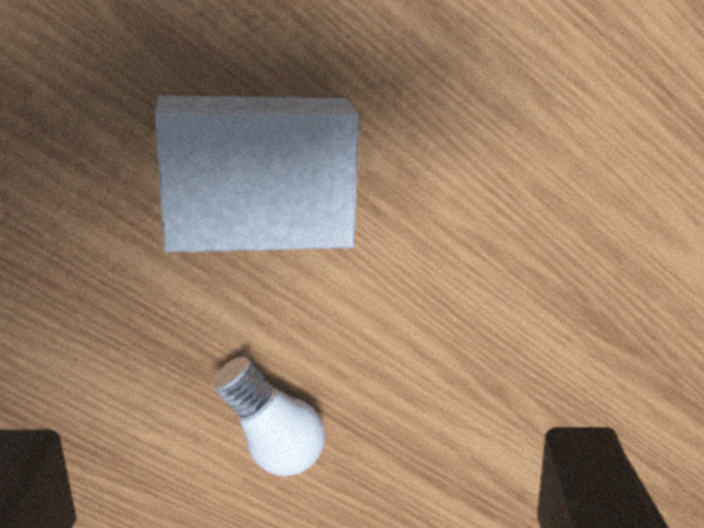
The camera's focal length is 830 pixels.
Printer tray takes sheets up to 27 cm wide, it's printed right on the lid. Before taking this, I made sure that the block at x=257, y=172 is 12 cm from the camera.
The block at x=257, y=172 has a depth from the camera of 12 cm.
